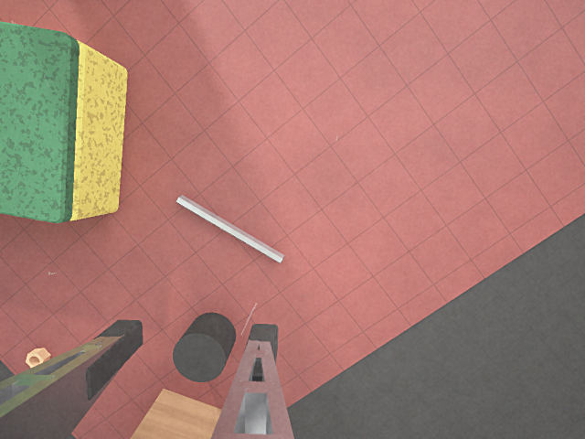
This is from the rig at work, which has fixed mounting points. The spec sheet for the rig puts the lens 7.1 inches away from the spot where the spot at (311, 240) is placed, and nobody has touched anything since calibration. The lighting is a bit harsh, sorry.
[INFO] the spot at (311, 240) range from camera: 7.1 inches.
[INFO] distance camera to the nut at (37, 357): 7.7 inches.
